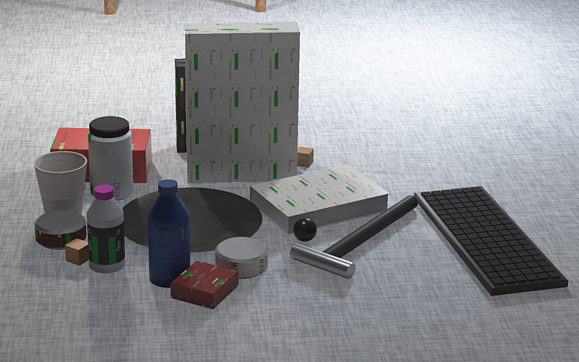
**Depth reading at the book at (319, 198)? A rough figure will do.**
Approx. 2.3 meters.

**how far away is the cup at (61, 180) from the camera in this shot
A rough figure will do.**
Approx. 2.2 meters.

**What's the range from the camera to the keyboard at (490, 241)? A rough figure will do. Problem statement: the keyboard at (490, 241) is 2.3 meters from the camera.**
2.3 meters.

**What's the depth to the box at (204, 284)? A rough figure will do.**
Approx. 2.1 meters.

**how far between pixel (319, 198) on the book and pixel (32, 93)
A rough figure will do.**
Approx. 0.9 meters.

